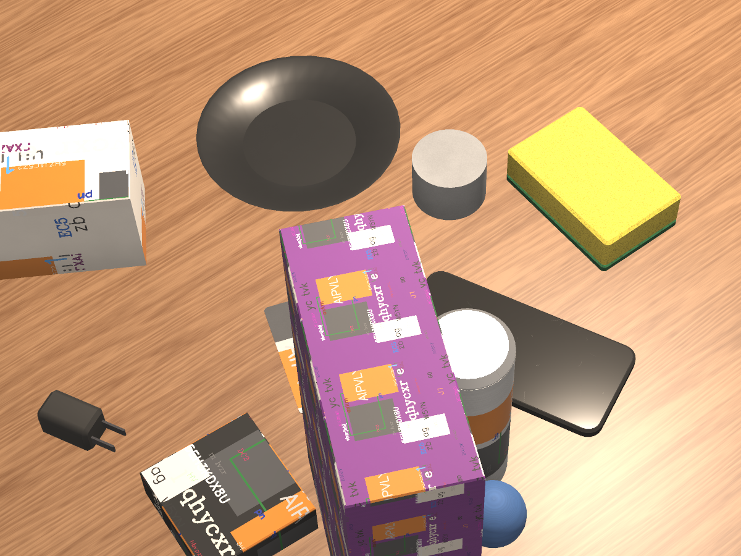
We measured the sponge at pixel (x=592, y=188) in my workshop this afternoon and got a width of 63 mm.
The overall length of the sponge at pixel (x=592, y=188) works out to 93 mm.
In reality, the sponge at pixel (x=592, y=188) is 63 mm wide.
